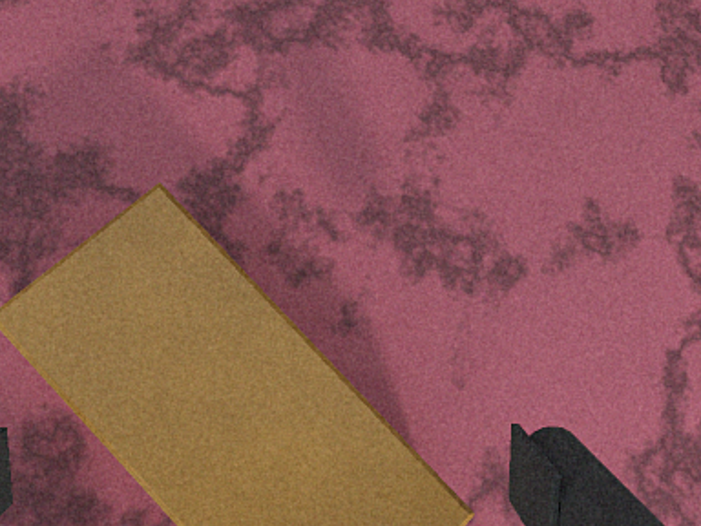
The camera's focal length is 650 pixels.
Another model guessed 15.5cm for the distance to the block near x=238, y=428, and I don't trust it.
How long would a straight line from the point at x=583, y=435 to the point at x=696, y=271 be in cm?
5.8 centimeters
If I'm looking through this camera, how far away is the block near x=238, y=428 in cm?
12.2 centimeters
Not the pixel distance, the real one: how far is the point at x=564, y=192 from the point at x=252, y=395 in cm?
10.5 centimeters
